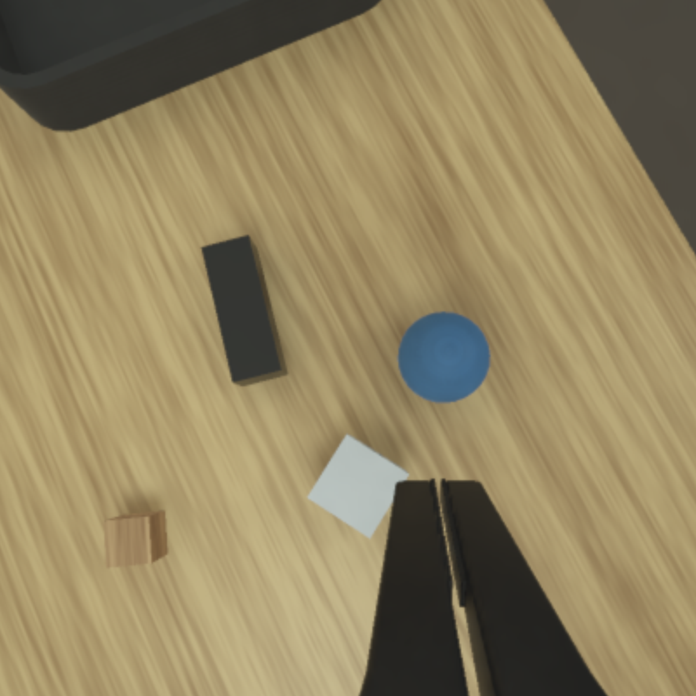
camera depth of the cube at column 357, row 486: 23.7 centimeters
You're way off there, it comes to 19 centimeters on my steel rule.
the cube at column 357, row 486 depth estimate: 19 centimeters
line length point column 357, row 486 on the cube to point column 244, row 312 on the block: 7.3 centimeters
